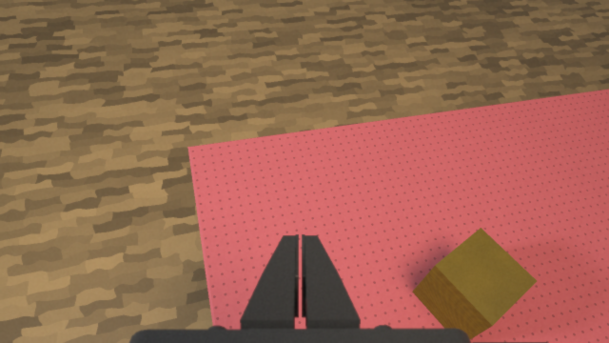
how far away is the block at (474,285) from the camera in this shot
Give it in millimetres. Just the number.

299

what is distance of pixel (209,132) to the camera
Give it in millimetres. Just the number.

1396

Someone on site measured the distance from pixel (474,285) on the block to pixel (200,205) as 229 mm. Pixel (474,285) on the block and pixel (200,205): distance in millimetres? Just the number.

229

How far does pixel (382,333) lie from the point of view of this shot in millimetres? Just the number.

83

